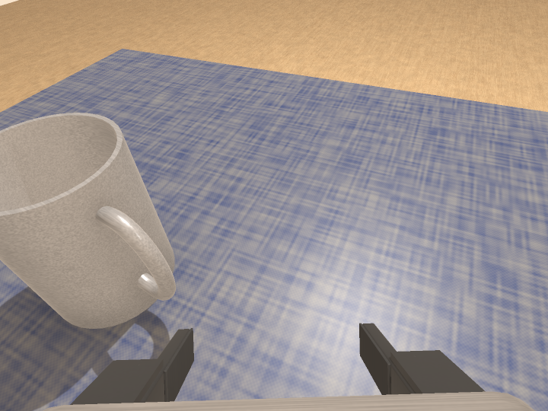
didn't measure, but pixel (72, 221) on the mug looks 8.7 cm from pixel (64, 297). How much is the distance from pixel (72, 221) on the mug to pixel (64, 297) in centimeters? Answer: ~6.4 cm
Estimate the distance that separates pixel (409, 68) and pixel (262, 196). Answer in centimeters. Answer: ~224.5 cm
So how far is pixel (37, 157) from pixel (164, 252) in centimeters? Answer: ~10.4 cm
